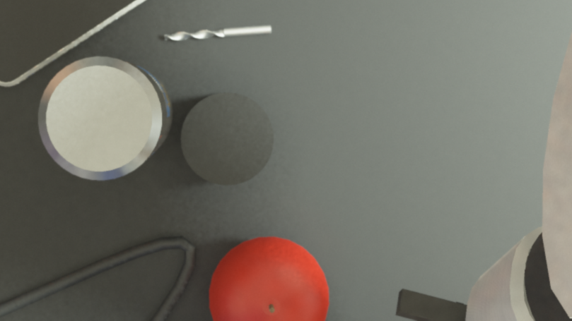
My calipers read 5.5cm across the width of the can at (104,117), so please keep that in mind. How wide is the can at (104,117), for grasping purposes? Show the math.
Physical span = 5.5 cm (as stated)
Answer: 5.5 cm
